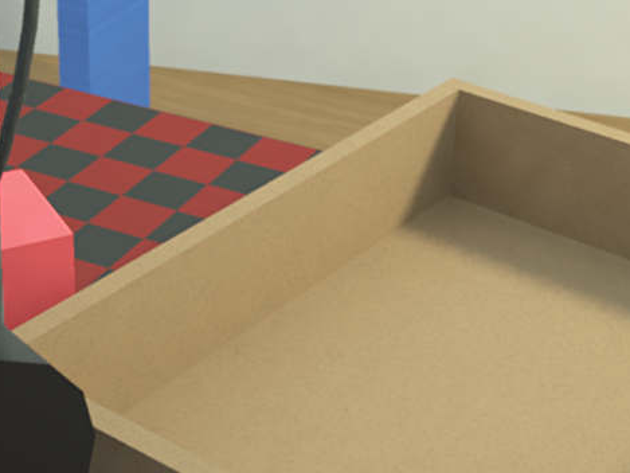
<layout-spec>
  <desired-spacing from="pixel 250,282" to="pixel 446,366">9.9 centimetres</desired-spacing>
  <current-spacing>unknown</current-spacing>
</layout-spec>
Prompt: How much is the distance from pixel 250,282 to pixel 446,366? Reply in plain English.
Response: approx 11.1 centimetres

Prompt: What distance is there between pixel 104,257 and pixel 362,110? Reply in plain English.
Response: Roughly 225.5 centimetres.

